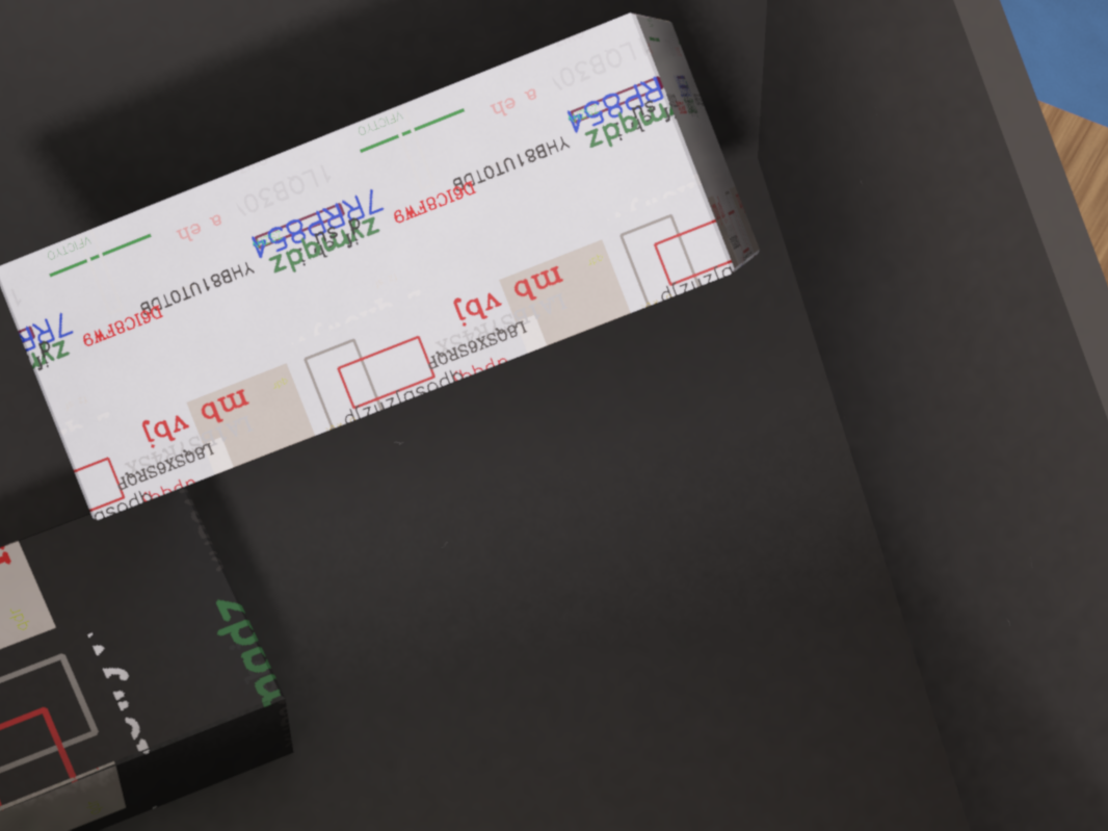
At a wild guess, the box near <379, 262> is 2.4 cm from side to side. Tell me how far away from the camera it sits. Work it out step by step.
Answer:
Physical size ≈ 6.2 cm
Endpoints: (328, 134), (429, 389)
Size in pixels = √((429 − 328)² + (389 − 134)²) = 274 px
Focal length ≈ 3460 px
Distance from the camera = focal length × physical size / size in pixels = 3460 × 6.2 / 274 = 78.3 cm
